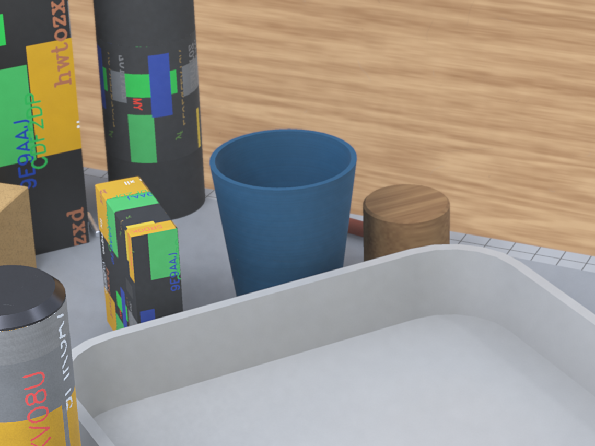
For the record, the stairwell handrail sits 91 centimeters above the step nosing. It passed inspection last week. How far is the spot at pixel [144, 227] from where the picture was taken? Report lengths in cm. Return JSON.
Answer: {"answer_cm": 92}
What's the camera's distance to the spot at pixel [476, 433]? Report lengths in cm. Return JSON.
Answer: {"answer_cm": 89}
